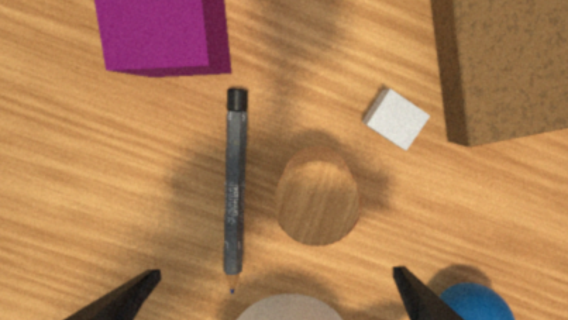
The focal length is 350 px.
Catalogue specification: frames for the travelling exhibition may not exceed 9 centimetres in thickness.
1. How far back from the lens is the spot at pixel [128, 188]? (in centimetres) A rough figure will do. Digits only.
21
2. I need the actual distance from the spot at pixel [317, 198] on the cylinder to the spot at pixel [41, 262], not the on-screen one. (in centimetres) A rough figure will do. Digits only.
18
